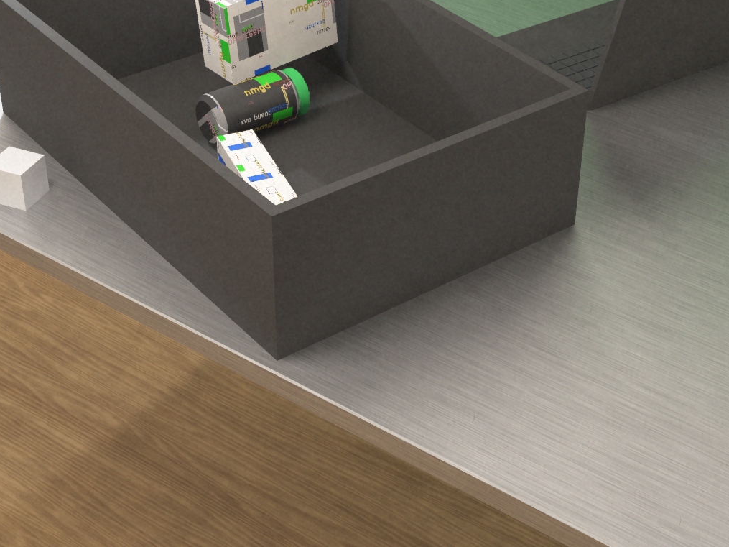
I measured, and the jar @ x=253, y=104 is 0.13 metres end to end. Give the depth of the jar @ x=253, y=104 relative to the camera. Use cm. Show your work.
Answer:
Physical span ~ 13.0 cm (your figure)
Edges: (198, 124), (307, 87)
Apparent span = sqrt((307 - 198)**2 + (124 - 87)**2) = 115 px
Focal length ~ 1490 px
Depth = focal length * physical span / apparent span = 1490 * 13.0 / 115 = 168.4 cm
